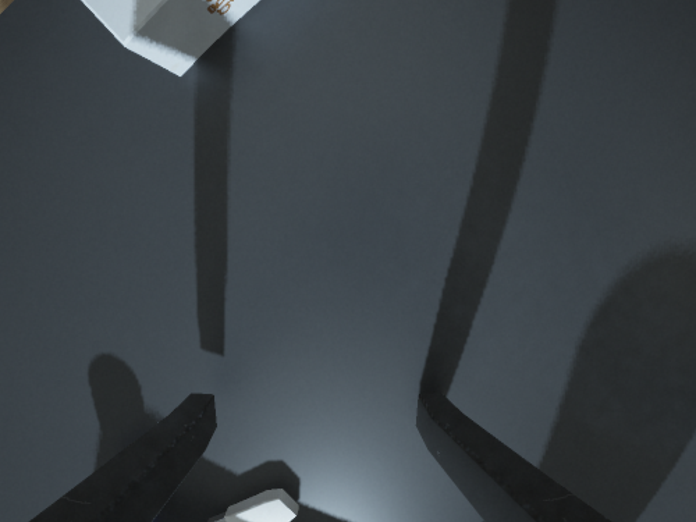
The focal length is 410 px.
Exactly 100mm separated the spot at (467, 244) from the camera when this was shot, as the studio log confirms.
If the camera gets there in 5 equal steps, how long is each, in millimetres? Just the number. 20
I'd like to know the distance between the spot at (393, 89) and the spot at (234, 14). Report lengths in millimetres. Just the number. 45
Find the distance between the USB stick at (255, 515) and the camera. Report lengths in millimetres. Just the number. 111
